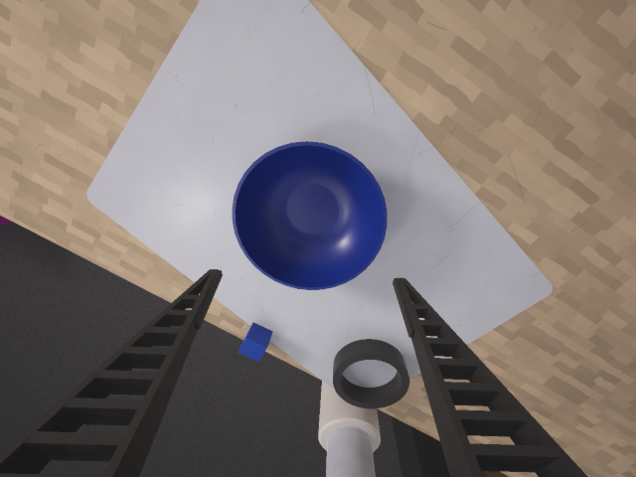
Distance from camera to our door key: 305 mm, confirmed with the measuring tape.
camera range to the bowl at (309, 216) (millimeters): 284
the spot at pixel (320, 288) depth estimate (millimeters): 264
